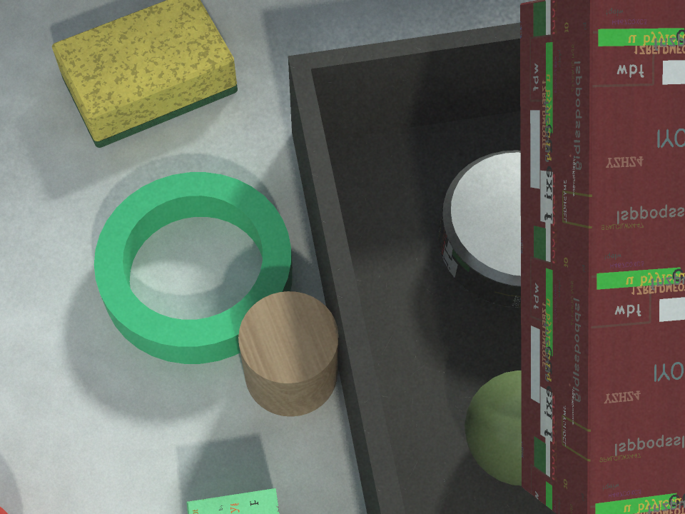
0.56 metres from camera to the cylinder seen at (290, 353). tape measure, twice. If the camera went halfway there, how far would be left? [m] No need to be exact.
0.28 metres.

